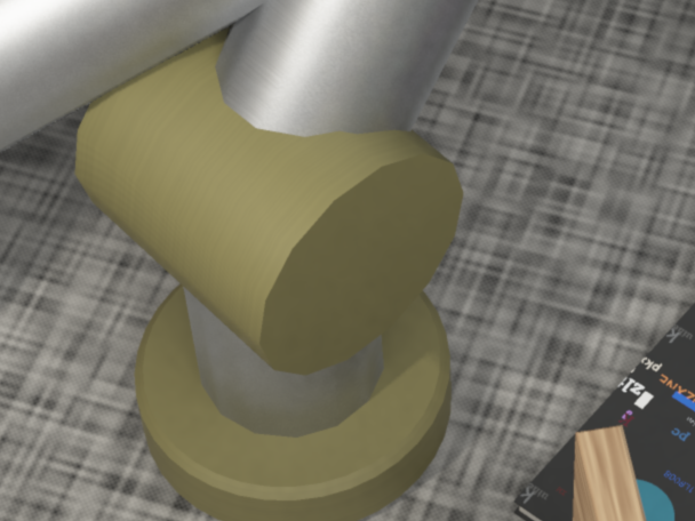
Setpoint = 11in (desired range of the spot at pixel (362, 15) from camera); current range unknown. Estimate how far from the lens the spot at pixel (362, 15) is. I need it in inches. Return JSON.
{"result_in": 34.6}
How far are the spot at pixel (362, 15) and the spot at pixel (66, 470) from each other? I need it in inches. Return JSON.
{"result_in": 11.2}
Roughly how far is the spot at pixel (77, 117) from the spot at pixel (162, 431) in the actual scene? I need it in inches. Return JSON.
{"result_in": 8.3}
